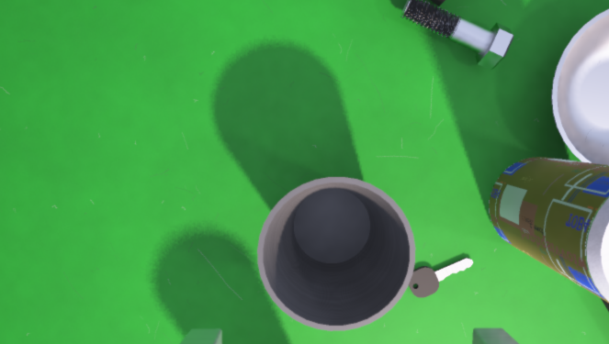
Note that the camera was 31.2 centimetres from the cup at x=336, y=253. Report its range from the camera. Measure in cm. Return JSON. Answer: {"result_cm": 31.2}
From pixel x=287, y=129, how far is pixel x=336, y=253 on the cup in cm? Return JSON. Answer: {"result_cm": 9.2}
